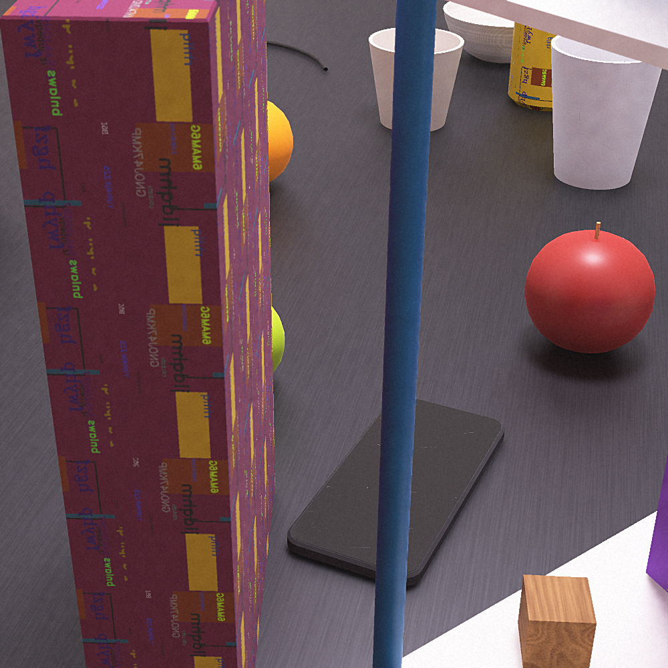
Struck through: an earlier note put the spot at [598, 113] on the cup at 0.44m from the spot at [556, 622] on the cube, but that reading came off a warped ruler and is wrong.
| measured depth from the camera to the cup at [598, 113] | 0.916m. |
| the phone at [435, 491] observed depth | 0.596m. |
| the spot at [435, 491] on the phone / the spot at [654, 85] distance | 0.467m. |
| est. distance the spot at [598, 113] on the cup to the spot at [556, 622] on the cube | 0.534m. |
